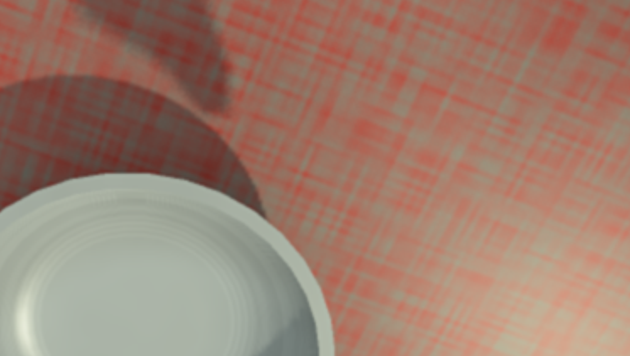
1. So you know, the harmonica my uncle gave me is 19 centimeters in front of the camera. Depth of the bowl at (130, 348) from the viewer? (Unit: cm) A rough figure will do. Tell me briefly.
Measured from the camera, the bowl at (130, 348) is 19 centimeters away.
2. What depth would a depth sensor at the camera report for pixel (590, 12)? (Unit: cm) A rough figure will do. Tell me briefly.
Along the camera's viewing axis, pixel (590, 12) is 19 centimeters out.
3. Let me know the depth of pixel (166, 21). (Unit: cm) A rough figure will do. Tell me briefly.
Along the camera's viewing axis, pixel (166, 21) is 18 centimeters out.
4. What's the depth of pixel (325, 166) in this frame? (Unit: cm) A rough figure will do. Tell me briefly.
Pixel (325, 166) sits 19 centimeters from the camera.
